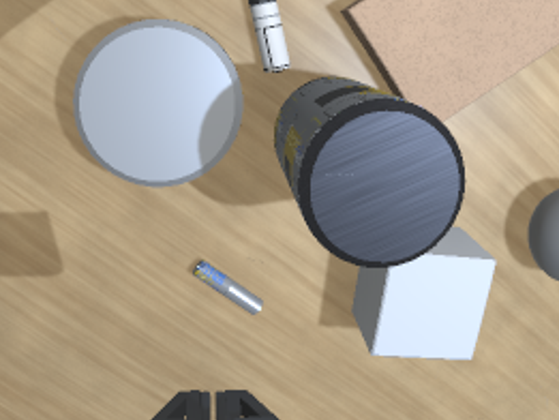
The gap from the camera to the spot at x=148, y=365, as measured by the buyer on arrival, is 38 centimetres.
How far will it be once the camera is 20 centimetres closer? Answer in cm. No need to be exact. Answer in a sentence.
That comes to 18 centimetres.
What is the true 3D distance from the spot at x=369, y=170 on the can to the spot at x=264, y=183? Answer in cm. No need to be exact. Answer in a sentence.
The spot at x=369, y=170 on the can and the spot at x=264, y=183 are 13 centimetres apart.
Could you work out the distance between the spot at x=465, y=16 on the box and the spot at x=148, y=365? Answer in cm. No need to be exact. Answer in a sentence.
Measured point to point, the spot at x=465, y=16 on the box and the spot at x=148, y=365 are 27 centimetres apart.
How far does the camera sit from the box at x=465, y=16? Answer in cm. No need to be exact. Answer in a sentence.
The camera is separated from the box at x=465, y=16 by 32 centimetres.
